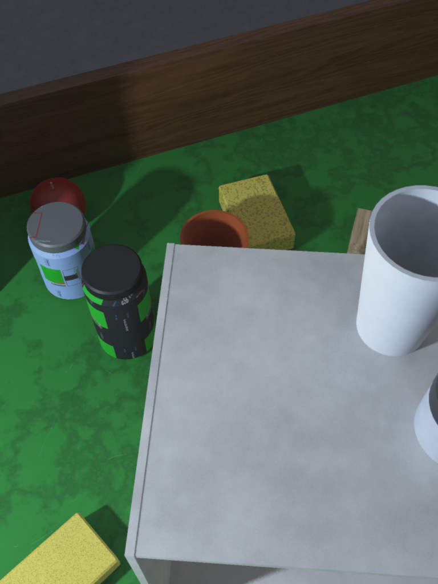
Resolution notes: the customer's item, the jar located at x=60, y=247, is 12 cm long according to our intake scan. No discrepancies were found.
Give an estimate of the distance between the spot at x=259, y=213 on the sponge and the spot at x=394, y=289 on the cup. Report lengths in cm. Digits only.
46
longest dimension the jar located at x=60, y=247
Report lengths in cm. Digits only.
12
